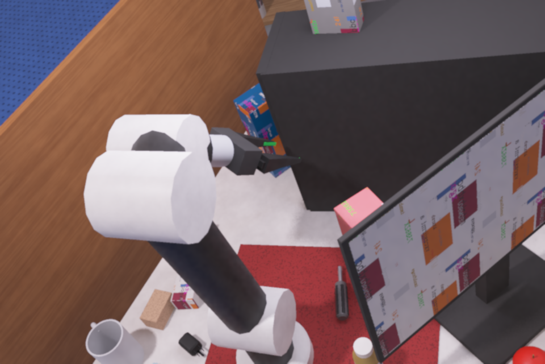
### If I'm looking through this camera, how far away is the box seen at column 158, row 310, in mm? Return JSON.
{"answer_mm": 1218}

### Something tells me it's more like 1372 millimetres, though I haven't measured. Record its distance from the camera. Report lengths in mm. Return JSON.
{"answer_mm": 1218}

